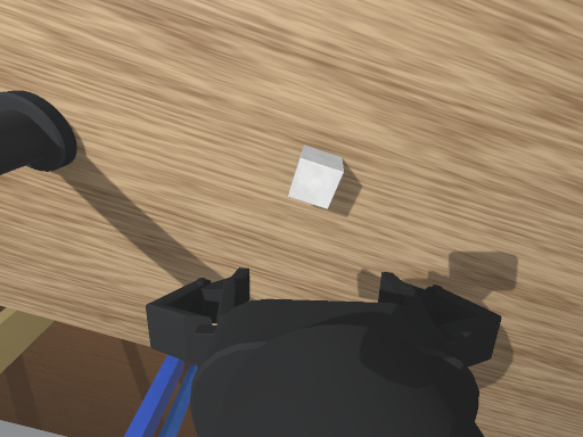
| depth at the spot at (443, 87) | 9.7 in |
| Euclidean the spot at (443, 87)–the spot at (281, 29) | 6.2 in |
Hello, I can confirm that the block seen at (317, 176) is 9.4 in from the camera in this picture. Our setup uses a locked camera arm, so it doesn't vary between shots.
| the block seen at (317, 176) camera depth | 9.4 in |
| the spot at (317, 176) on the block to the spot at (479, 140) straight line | 6.2 in |
